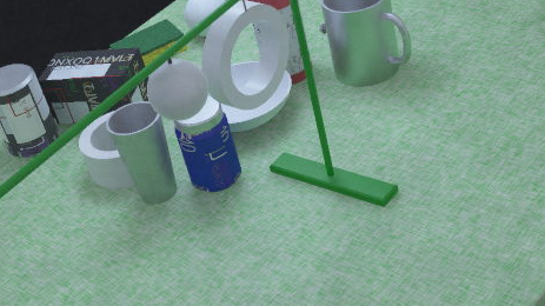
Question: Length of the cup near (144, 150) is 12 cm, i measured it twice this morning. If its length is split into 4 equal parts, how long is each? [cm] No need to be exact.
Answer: 3 cm.

